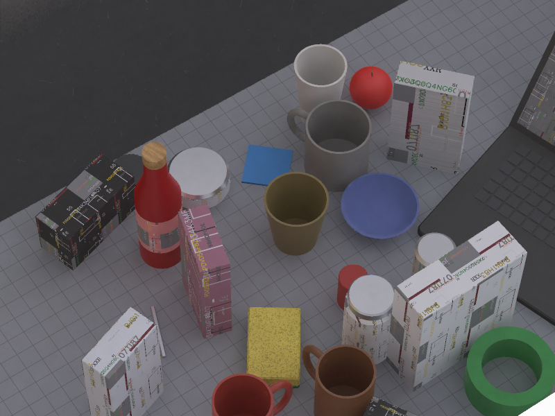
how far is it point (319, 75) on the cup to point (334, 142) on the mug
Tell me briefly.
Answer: 0.09 m or so.
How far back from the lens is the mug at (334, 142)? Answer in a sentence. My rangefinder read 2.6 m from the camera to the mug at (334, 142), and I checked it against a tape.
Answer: The depth is 2.6 m.
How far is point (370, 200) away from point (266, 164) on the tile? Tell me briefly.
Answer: 0.15 m
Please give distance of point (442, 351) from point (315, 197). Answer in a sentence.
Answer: It comes to 0.28 m.
